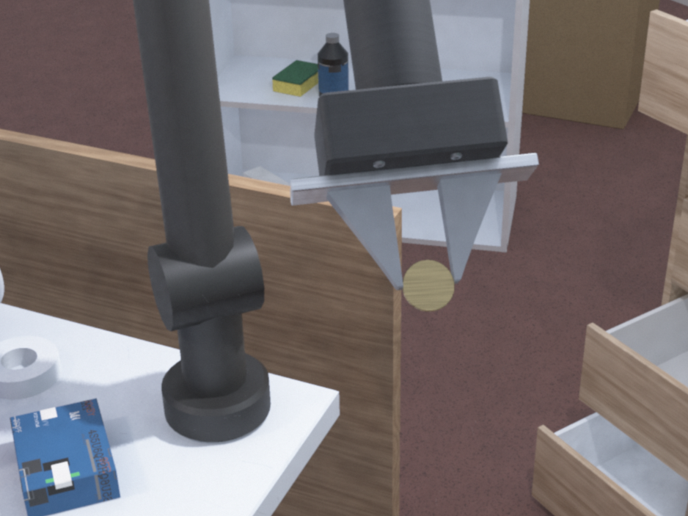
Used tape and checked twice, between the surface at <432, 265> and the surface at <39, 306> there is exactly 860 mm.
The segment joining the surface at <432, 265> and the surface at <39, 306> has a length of 860 mm.
